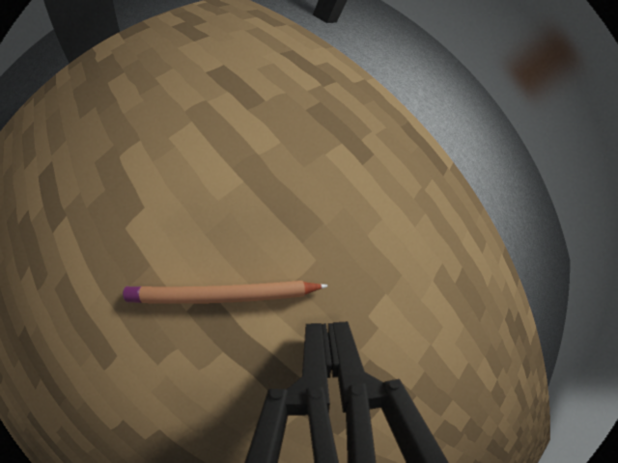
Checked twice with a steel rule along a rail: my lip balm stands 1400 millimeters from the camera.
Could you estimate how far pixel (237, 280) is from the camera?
115 millimeters
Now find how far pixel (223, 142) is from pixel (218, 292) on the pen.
93 millimeters
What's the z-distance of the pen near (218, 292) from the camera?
102 millimeters
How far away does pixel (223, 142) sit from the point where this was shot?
131 millimeters
